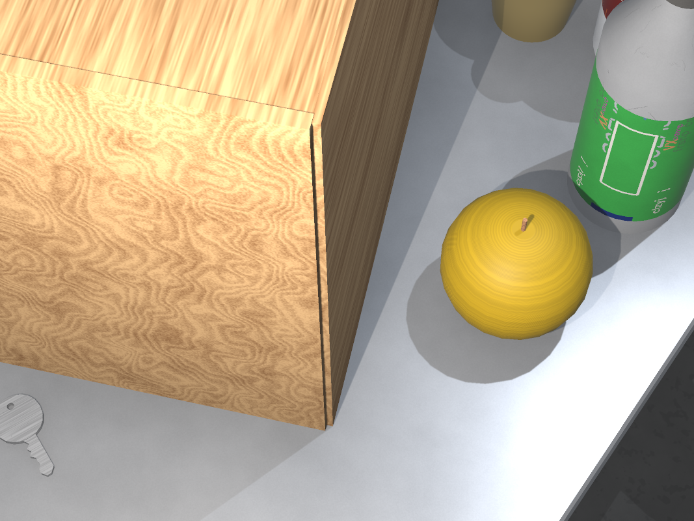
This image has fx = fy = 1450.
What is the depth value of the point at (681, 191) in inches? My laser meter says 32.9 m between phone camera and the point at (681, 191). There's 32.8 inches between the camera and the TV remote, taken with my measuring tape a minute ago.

That 32.9 m doesn't fit this picture. I'd estimate 32.9 inches.

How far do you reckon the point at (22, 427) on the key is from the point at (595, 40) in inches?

16.6 inches

